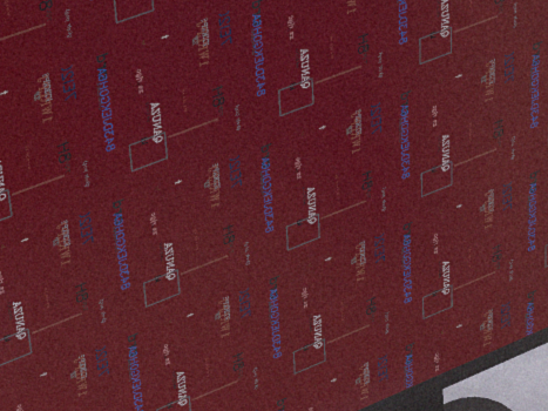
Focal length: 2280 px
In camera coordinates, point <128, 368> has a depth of 101.2 cm.
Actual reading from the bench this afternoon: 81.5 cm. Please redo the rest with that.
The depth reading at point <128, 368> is 81.5 cm.
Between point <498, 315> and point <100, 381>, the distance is 18 cm.
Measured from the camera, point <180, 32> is 75.2 cm away.
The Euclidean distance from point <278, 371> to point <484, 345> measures 9.9 cm.
